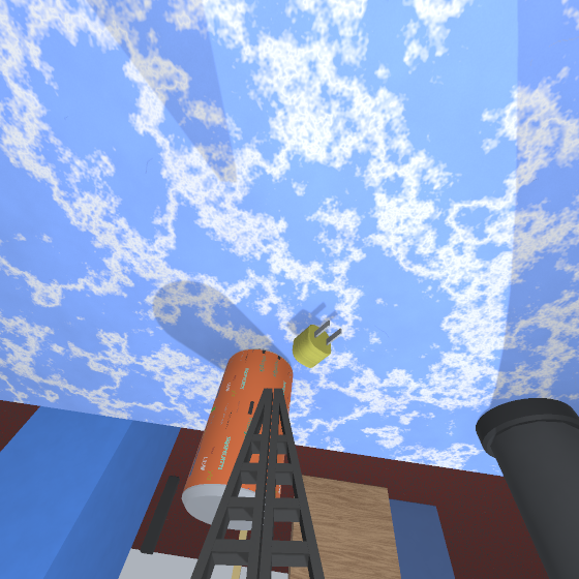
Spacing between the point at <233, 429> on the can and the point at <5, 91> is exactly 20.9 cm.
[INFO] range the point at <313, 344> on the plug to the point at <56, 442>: 98.1 cm
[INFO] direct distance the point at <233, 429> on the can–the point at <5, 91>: 20.9 cm
